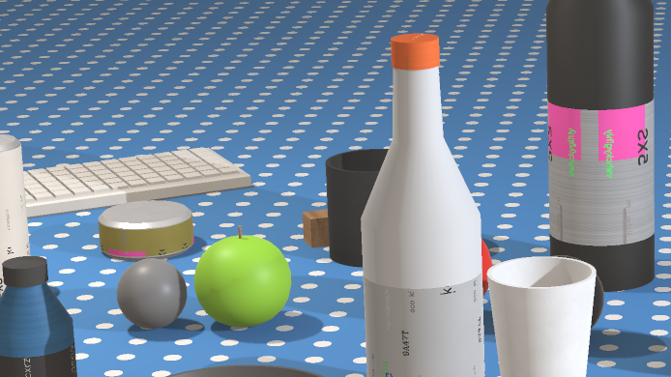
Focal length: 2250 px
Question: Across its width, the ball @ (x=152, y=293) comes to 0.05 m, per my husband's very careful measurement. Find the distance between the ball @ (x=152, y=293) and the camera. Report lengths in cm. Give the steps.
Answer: True span = 5.0 cm, as given
Opposite edges: (117, 293), (186, 293)
Span in the image = 186 - 117 = 69 px
Distance from the camera = focal length × true span / span in the image = 2250 × 5.0 / 69 = 163.0 cm
